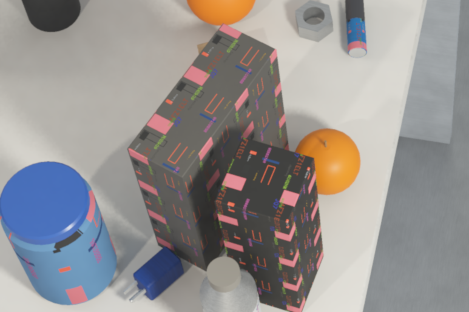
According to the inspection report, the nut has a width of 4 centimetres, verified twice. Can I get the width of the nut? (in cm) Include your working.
Actual span = 4.0 cm (given)
Answer: 4.0 cm
